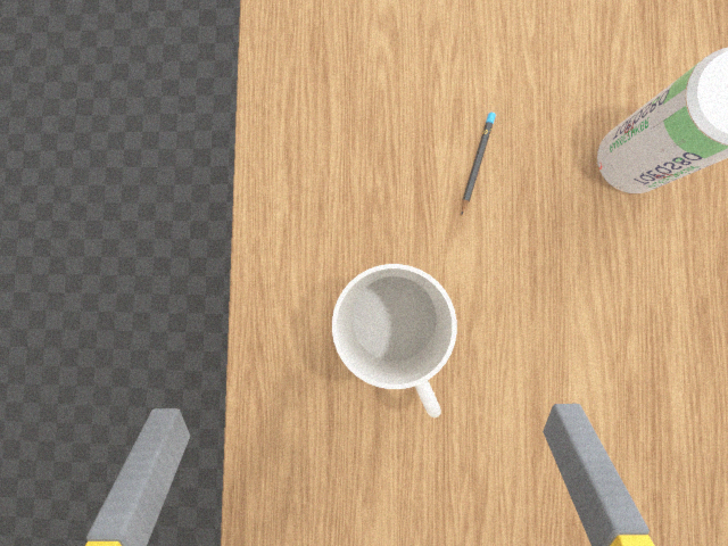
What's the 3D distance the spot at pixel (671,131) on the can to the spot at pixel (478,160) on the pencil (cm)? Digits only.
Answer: 14.5
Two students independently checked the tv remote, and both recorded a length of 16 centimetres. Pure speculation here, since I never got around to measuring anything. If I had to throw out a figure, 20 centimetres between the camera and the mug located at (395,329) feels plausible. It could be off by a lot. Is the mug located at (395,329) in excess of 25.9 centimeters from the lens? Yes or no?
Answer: Yes
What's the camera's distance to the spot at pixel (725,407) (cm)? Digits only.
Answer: 35.3
